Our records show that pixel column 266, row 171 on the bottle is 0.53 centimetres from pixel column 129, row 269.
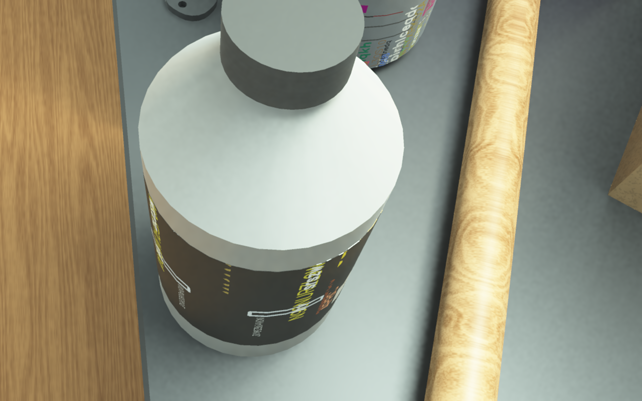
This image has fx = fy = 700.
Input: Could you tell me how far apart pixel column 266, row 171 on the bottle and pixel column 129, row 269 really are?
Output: It looks closer to 92.9 centimetres, so I'd double-check that 0.53 centimetres.
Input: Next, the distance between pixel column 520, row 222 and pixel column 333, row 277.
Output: 12.6 centimetres
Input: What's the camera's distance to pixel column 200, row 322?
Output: 23.2 centimetres
